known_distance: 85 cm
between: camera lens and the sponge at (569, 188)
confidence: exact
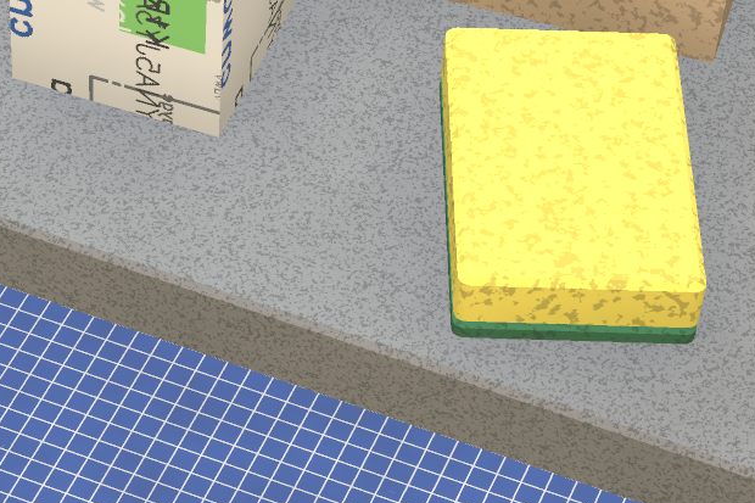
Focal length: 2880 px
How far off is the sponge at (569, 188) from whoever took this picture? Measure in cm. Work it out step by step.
Distance ≈ 85.0 cm (given)
Answer: 85.0 cm
